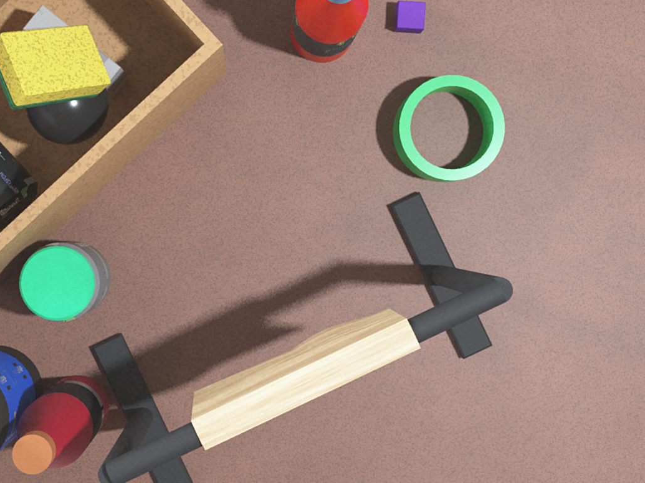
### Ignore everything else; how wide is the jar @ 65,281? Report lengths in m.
approximately 0.067 m

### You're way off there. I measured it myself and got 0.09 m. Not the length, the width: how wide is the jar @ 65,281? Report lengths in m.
0.09 m

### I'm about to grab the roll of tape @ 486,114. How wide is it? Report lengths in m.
approximately 0.135 m

